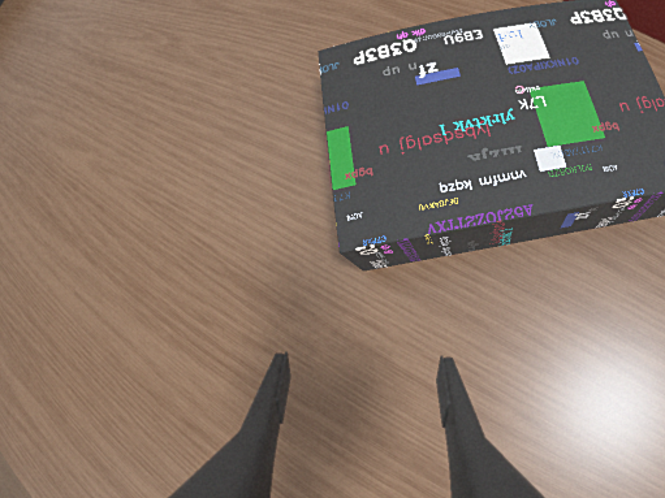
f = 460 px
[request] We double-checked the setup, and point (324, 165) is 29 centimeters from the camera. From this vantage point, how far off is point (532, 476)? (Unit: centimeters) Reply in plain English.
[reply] Point (532, 476) is at a depth of 20.6 centimeters.
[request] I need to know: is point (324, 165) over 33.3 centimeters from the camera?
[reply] no
